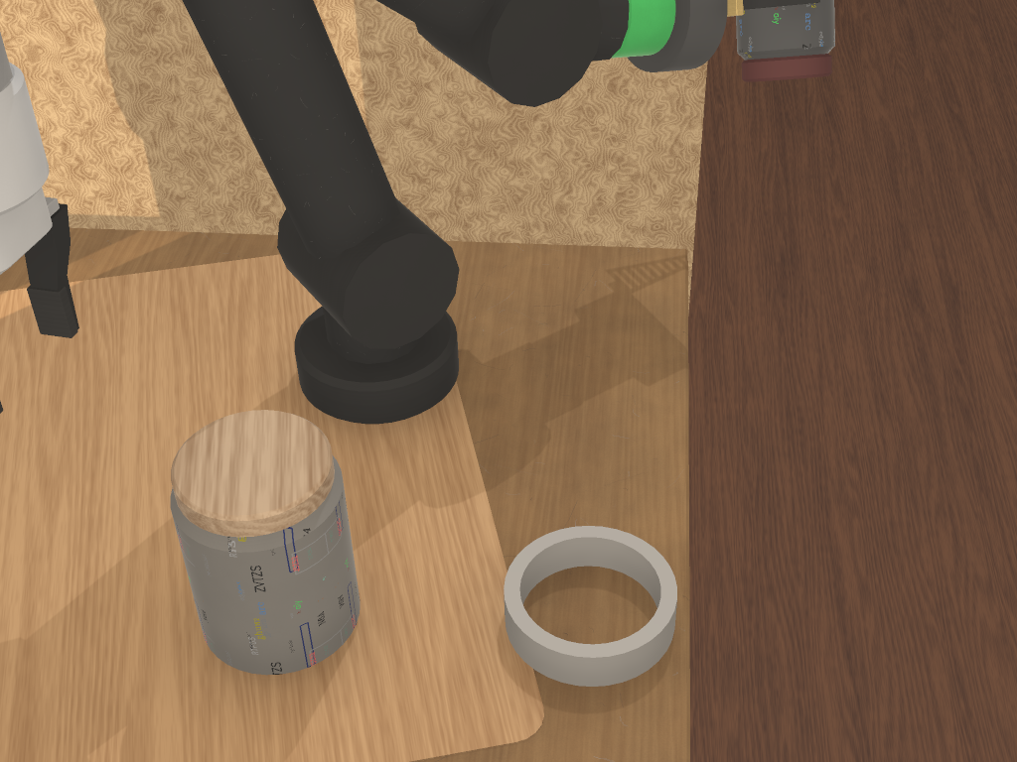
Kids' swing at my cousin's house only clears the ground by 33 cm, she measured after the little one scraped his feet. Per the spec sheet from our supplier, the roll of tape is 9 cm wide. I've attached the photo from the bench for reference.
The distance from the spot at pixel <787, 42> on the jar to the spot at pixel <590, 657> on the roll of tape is 44 cm.
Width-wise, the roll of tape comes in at 9 cm.
